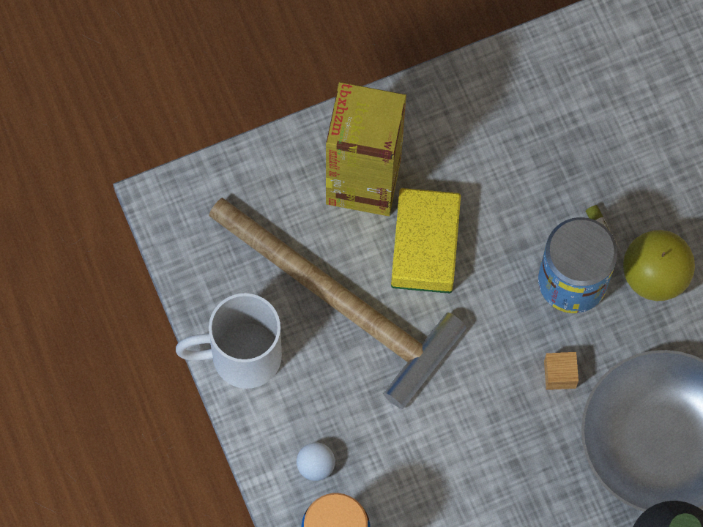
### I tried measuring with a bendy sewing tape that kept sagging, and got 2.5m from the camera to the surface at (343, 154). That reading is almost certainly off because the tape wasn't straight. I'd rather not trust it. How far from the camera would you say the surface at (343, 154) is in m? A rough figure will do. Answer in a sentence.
I'd estimate 2.8m.

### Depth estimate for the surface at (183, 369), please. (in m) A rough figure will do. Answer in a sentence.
Its depth is about 3.7m.

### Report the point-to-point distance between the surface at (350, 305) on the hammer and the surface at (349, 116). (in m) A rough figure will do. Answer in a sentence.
I'd say 0.2m.

